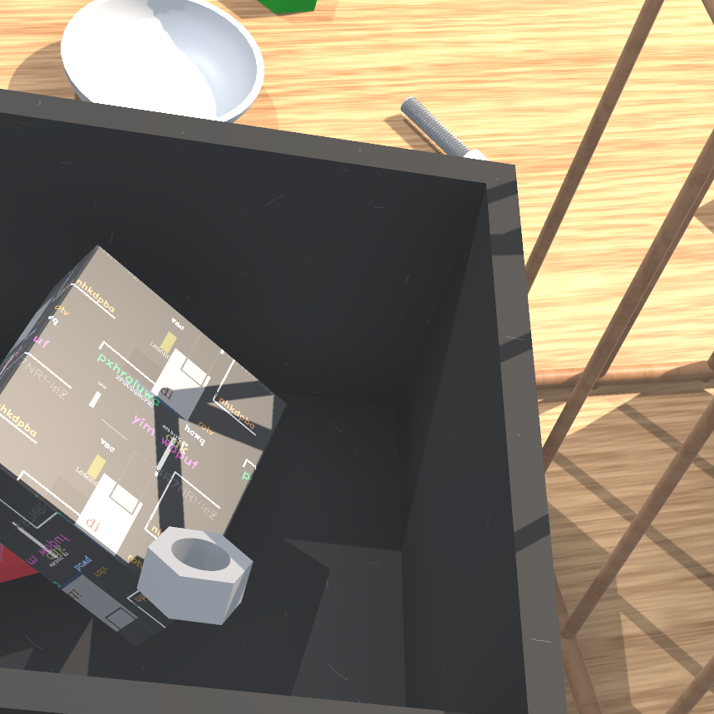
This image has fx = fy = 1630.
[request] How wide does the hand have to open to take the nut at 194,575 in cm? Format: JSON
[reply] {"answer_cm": 2.8}
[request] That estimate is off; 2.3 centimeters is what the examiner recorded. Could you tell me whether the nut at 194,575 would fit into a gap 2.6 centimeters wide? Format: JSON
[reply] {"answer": true}
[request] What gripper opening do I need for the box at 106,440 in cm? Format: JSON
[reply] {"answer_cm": 6.7}
